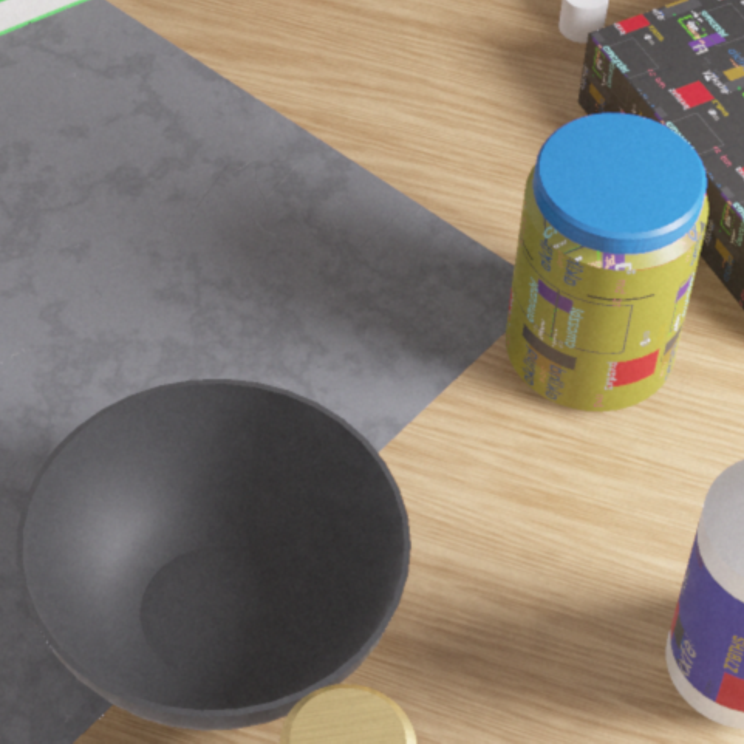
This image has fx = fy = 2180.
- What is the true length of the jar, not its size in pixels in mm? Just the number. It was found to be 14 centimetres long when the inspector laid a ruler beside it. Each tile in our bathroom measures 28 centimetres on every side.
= 140
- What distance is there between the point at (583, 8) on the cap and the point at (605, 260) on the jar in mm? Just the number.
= 261
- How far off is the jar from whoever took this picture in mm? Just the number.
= 933
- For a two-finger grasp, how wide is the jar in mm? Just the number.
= 77
